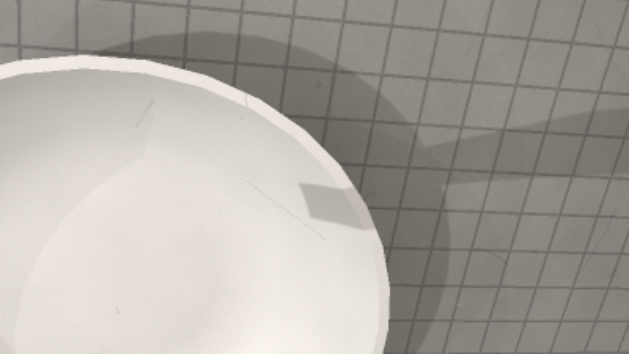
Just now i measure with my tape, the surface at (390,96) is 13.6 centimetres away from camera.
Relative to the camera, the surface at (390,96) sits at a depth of 13.6 centimetres.
